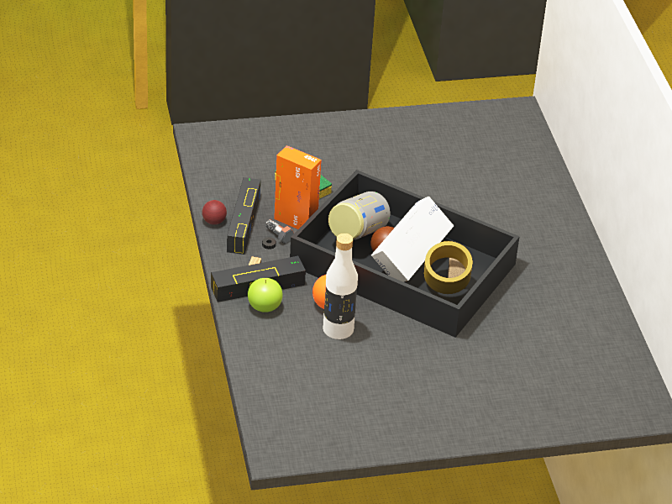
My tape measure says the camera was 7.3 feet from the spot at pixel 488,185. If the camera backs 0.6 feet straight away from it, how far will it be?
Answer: 7.9 feet.
